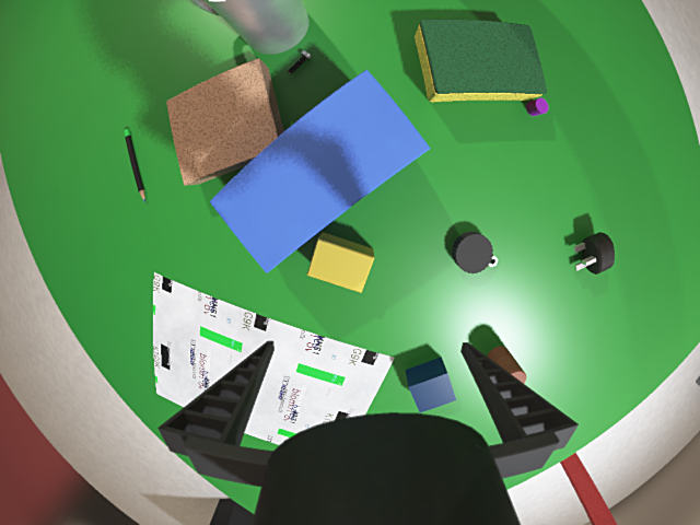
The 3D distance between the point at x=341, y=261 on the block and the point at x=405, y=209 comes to 7.7 cm.
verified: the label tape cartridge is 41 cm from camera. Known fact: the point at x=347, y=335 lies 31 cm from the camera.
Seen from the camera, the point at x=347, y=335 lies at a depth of 31 cm.
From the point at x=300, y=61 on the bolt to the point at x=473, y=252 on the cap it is 24.1 cm.
